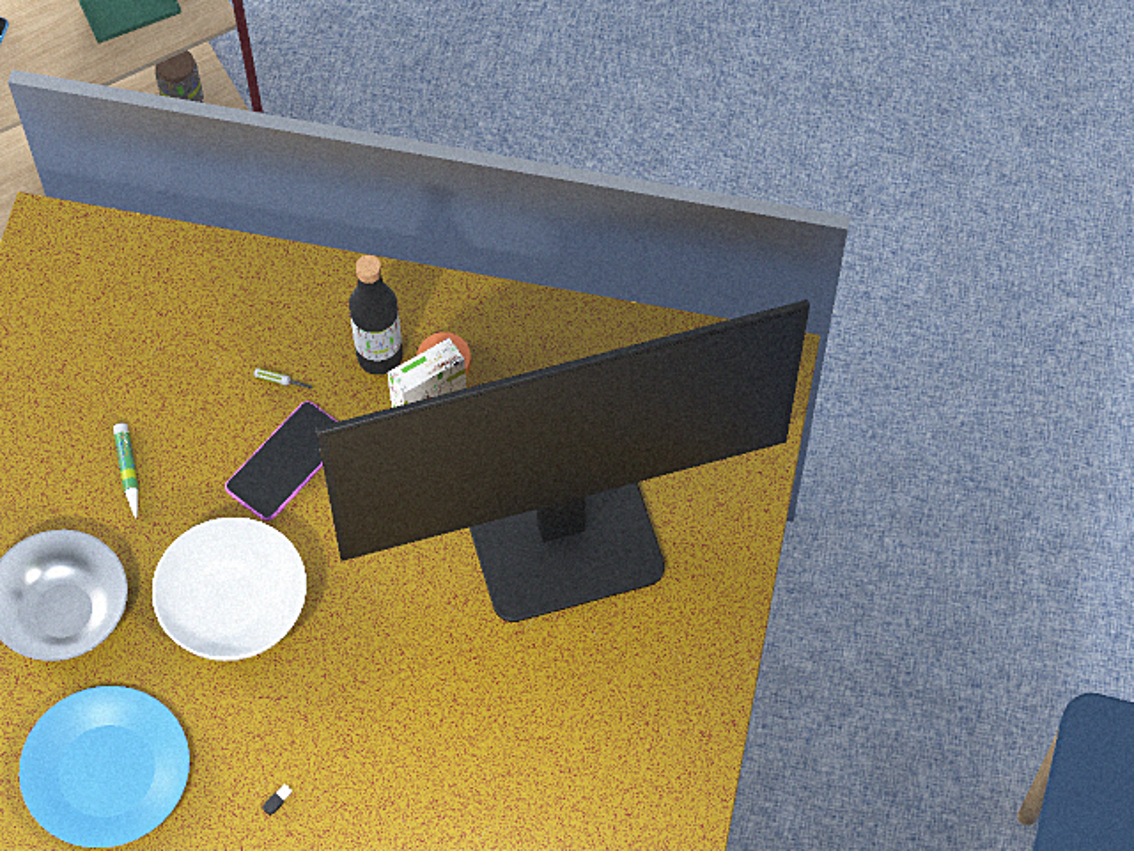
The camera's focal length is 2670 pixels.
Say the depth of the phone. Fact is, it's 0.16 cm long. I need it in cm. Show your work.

0.16 cm can't be right, so I'll go by the picture.
True size ~ 15.9 cm
Endpoints: (244, 506), (328, 416)
Size in pixels = sqrt((328 - 244)**2 + (506 - 416)**2) = 123 px
Depth = focal length * true size / size in pixels = 2670 * 15.9 / 123 = 345.1 cm
